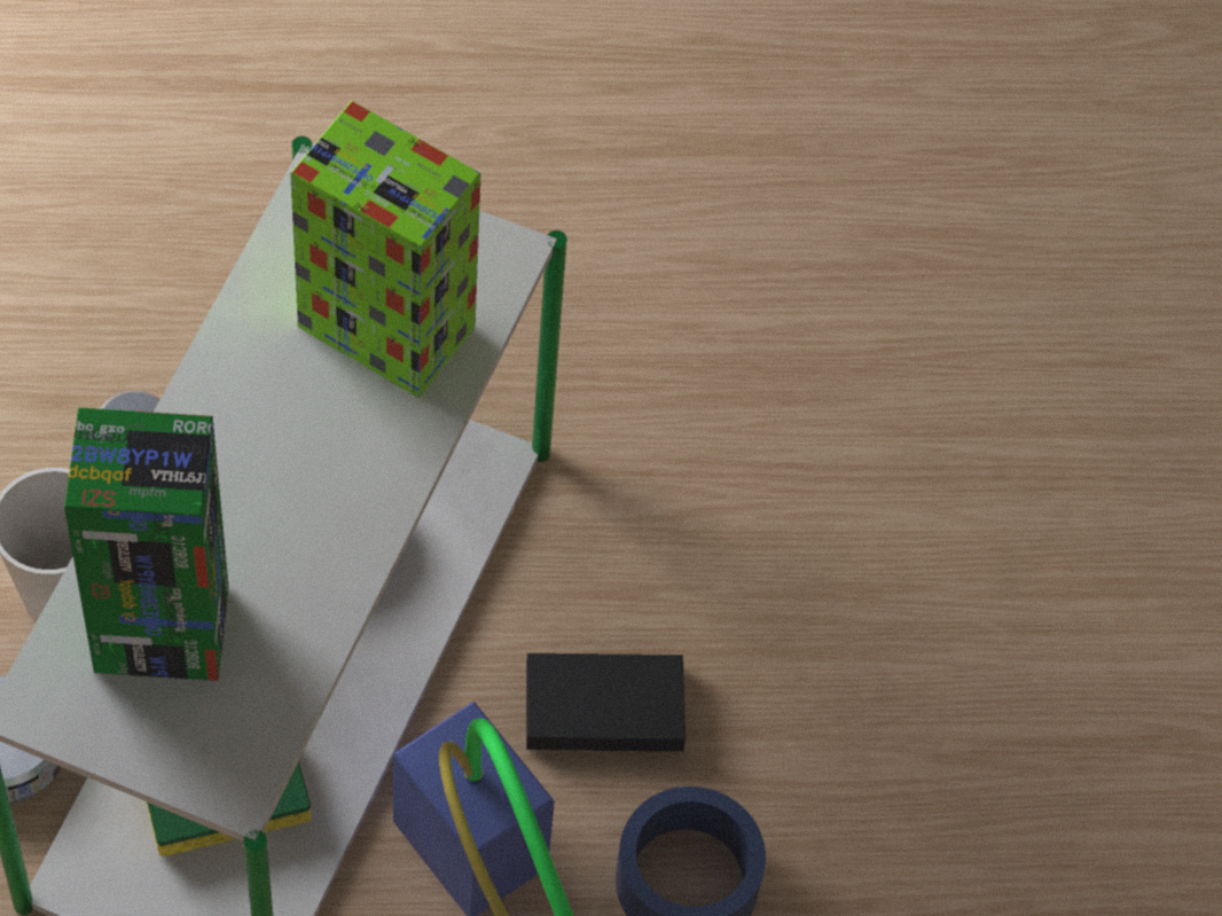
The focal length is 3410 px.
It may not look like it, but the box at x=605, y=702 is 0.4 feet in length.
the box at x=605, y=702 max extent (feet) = 0.4
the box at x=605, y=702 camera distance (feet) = 8.7
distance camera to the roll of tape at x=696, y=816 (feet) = 8.5
